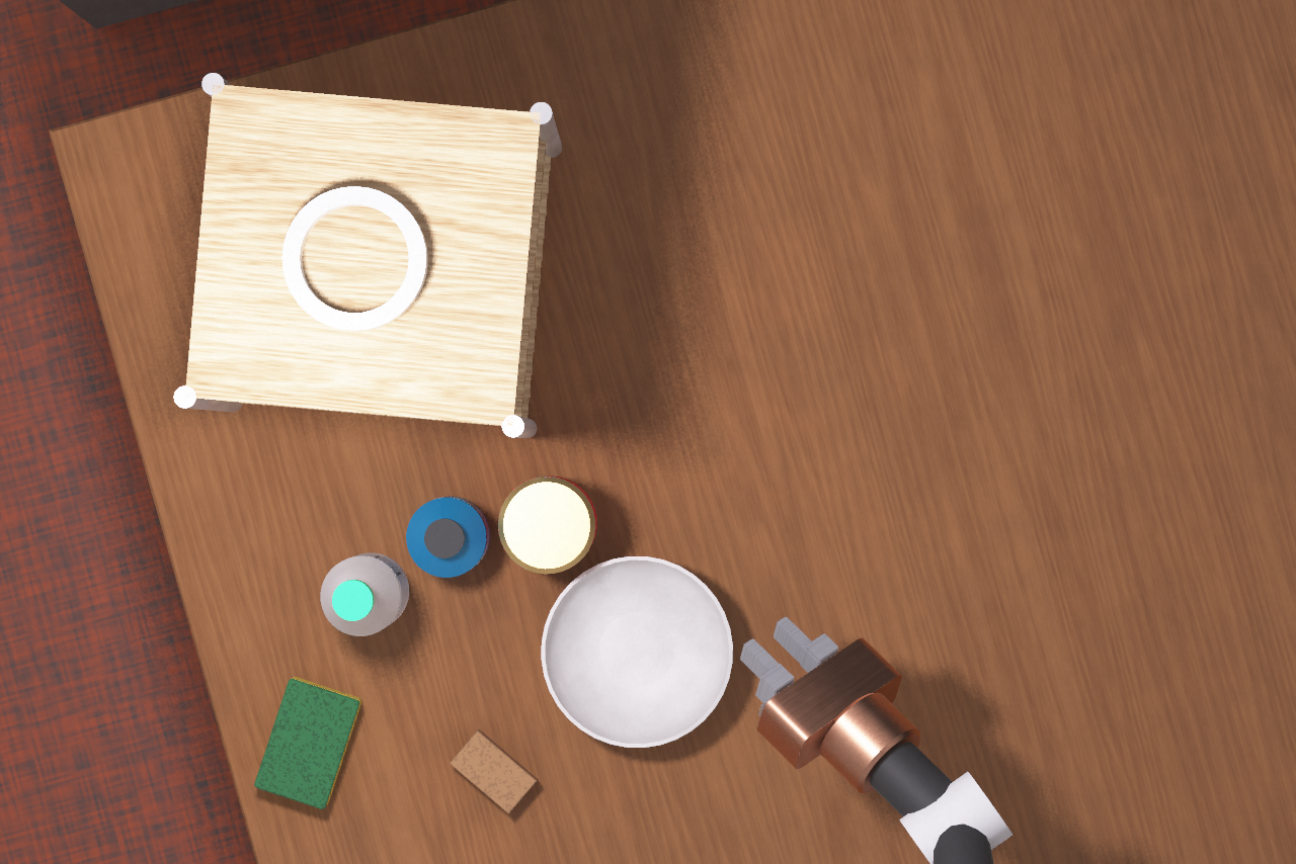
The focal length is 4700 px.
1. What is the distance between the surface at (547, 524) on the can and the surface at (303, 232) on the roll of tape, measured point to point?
About 0.4 metres.
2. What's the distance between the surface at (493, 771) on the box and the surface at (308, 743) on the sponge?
About 0.15 metres.
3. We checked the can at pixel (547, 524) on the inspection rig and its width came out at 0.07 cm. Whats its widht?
It looks closer to 0.07 metres, so I'd double-check that 0.07 cm.
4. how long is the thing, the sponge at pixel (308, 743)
About 0.09 metres.
